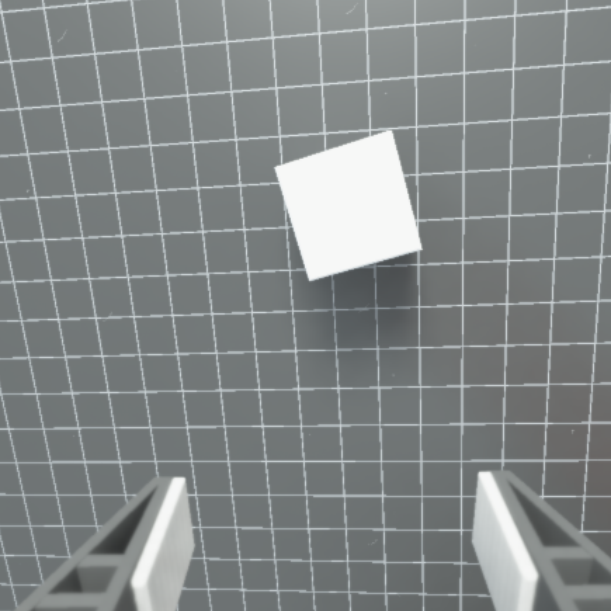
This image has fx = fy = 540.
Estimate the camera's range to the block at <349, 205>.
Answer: roughly 243 millimeters
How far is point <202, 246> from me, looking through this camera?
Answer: roughly 311 millimeters
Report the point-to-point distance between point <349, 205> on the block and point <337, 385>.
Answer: roughly 120 millimeters
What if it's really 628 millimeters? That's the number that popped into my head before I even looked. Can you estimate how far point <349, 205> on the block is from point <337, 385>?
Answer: roughly 120 millimeters
